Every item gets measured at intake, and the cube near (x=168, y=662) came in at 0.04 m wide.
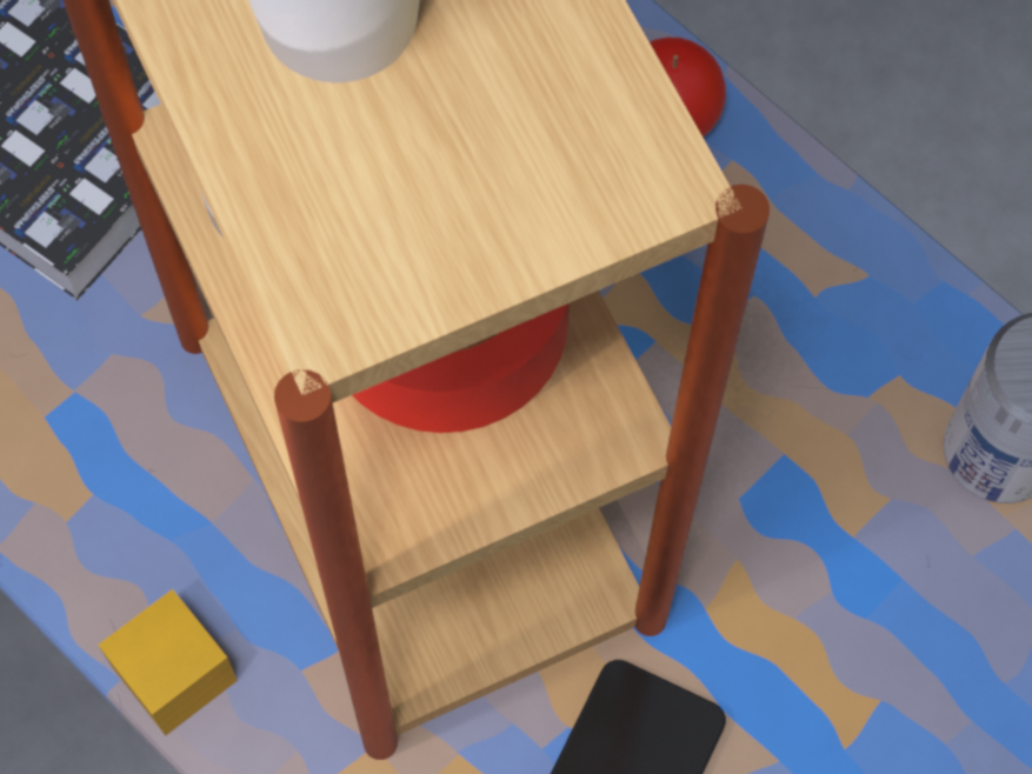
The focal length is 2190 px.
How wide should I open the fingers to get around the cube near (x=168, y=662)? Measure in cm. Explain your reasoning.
True size = 4.0 cm (your figure)
No estimate is needed, so the answer is 4.0 cm.
